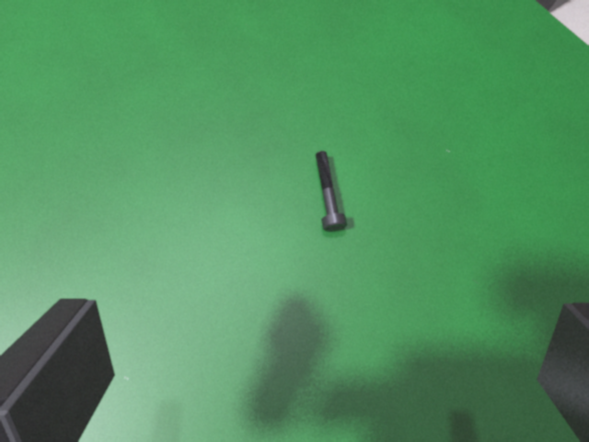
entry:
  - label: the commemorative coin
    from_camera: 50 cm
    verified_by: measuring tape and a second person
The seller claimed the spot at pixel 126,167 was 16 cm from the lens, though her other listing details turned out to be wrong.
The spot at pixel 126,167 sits 19 cm from the camera.
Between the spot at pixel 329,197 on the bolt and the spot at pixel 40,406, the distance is 14 cm.
